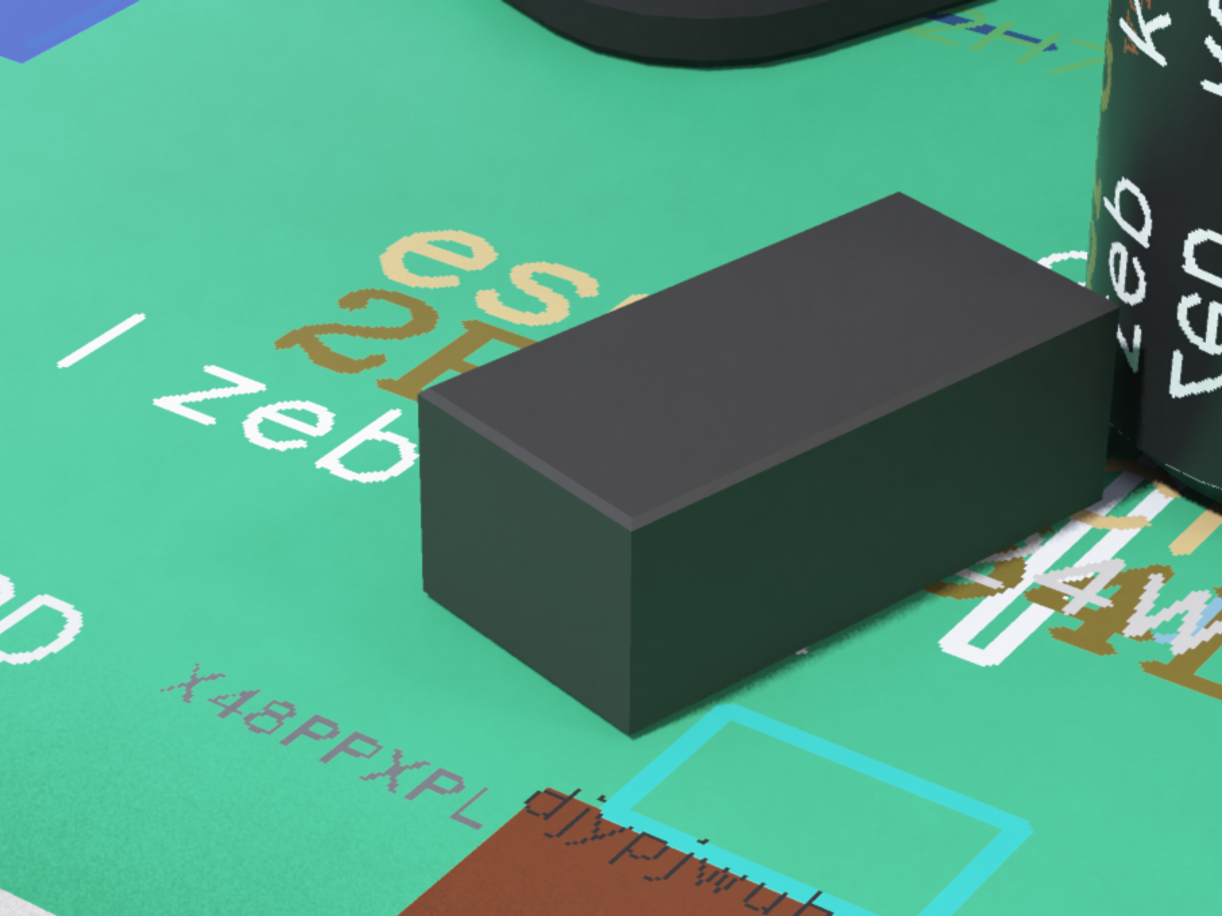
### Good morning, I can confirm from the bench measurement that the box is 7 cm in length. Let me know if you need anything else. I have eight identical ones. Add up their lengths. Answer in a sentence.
That would be 56 cm.

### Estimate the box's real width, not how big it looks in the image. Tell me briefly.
4 cm

